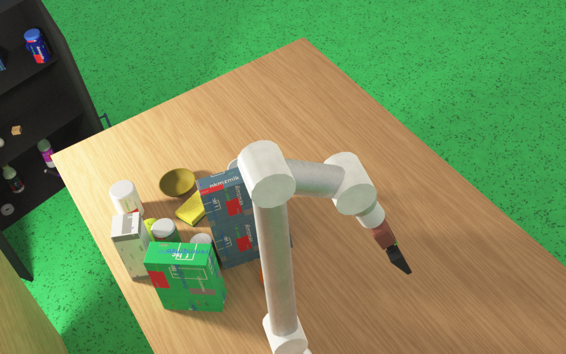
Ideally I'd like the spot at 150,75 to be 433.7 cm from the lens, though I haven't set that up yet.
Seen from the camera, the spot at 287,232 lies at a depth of 128.3 cm.
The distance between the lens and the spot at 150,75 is 396.7 cm.
